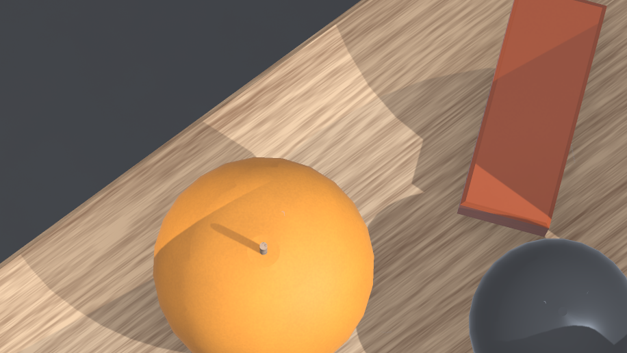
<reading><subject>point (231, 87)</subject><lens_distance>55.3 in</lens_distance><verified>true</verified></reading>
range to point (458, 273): 31 in
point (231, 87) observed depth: 55.3 in
